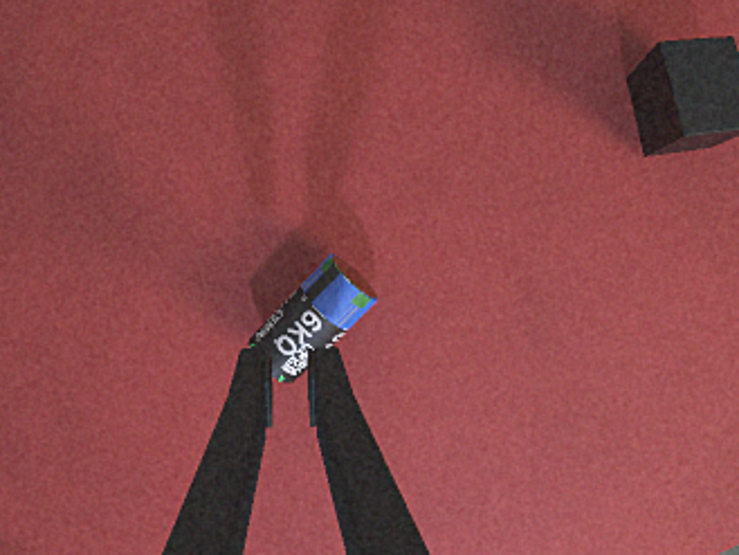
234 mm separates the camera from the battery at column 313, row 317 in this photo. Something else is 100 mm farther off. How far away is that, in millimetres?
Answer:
334 mm.
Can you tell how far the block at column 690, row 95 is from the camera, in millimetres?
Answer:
Around 176 mm.
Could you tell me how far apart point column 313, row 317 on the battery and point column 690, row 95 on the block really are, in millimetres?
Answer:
Around 197 mm.
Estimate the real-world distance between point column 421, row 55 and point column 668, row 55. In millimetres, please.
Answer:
Around 127 mm.
